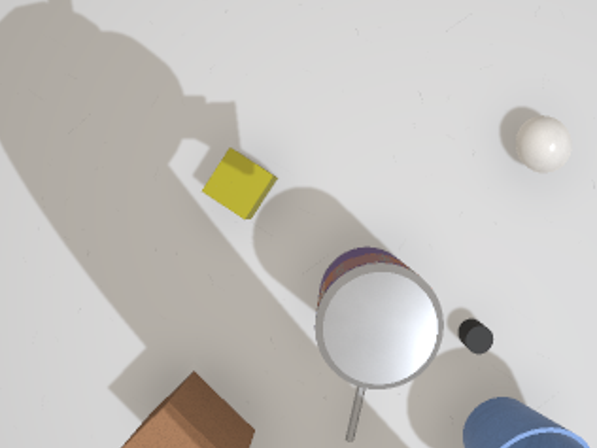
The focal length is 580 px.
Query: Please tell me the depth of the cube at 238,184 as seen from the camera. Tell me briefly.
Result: 376 millimeters from the camera.
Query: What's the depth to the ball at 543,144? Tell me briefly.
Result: About 360 millimeters from the camera.
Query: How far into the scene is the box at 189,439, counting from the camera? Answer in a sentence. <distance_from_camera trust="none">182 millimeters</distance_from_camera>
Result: The camera is 344 millimeters from the box at 189,439.
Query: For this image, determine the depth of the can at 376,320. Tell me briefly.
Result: 286 millimeters.
